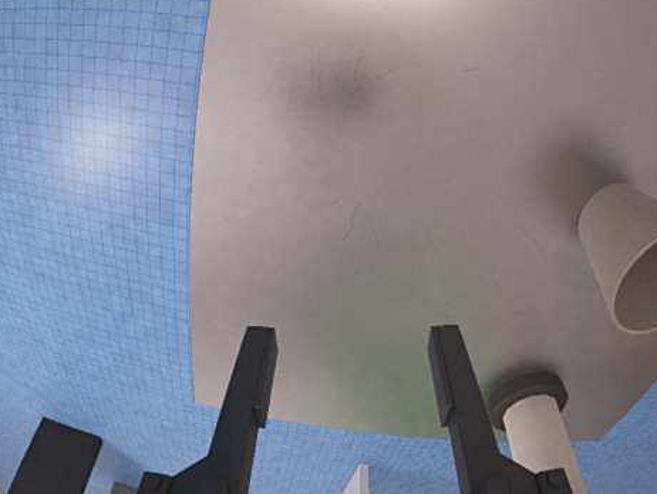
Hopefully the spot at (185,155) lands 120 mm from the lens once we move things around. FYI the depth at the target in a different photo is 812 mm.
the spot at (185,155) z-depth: 1006 mm
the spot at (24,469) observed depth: 1574 mm
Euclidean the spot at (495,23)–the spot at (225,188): 210 mm
